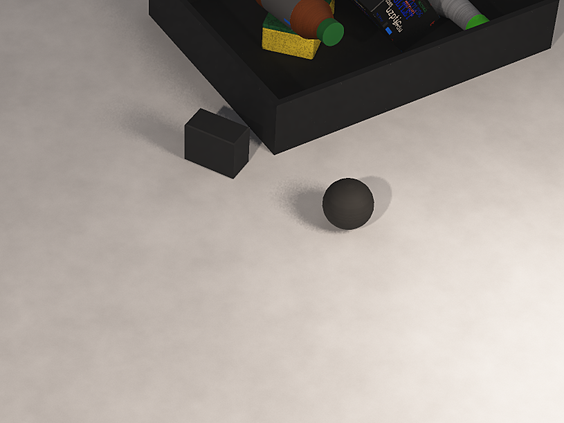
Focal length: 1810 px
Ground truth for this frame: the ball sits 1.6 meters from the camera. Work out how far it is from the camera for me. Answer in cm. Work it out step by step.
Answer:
Depth ~ 160.0 cm (from the question)
There's nothing to calculate: the depth is 160.0 cm.
